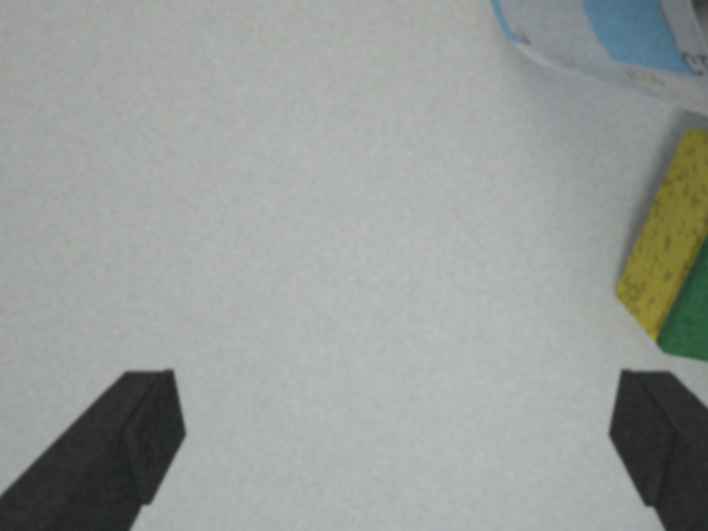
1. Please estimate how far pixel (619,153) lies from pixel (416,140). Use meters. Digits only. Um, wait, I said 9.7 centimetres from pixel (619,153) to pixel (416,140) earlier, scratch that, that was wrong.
0.071
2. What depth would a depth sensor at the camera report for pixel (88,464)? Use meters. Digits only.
0.08
